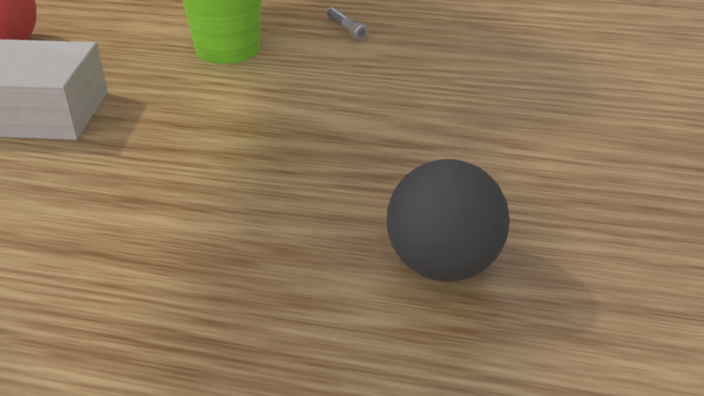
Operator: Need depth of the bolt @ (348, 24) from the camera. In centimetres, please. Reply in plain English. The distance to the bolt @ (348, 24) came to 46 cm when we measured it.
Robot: The bolt @ (348, 24) sits 46 centimetres from the camera.
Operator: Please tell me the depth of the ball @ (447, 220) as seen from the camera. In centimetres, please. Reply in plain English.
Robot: The distance from the camera to the ball @ (447, 220) is 26.9 centimetres.
